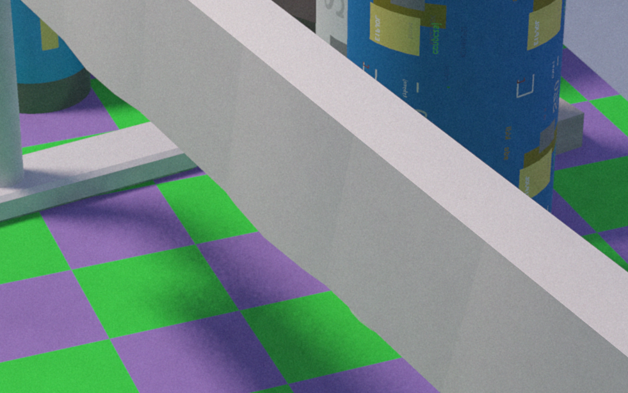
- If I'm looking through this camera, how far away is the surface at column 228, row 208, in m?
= 0.837
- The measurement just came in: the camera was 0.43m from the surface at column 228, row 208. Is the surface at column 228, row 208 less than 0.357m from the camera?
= nope
